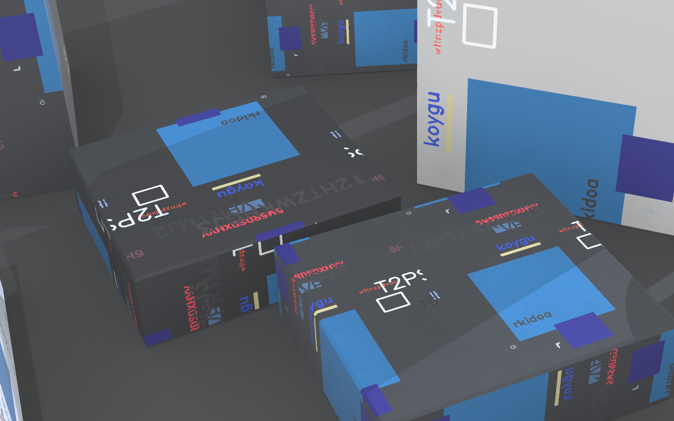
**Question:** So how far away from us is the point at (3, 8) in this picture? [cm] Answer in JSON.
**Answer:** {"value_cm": 35.8}

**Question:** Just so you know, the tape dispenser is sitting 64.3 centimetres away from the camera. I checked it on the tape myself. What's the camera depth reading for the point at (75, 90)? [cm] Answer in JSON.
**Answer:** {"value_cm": 45.4}

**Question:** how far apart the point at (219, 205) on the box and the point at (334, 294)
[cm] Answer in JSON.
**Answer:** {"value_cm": 5.6}

